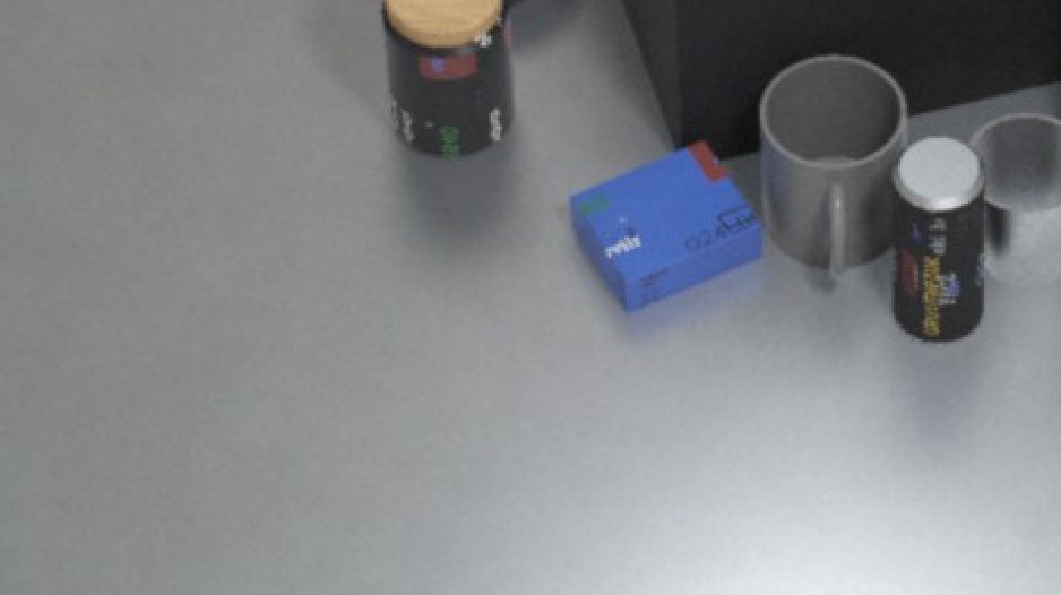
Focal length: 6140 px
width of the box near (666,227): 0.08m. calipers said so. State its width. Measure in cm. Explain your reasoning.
Physical size = 8.0 cm (your figure)
Answer: 8.0 cm
